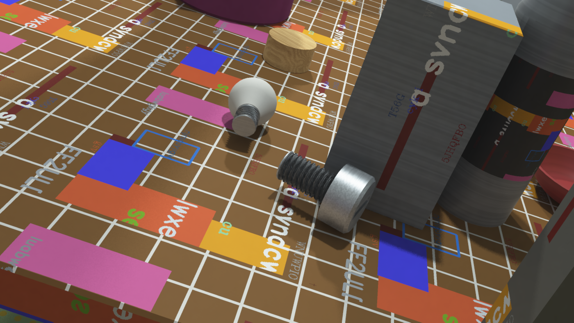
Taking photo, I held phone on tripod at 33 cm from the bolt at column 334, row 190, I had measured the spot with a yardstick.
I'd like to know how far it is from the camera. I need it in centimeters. 33 cm
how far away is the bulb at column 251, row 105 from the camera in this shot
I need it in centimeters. 39.7 cm
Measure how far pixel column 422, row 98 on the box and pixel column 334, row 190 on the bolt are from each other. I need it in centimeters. 7.3 cm
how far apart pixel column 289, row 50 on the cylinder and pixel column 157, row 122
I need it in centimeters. 16.4 cm
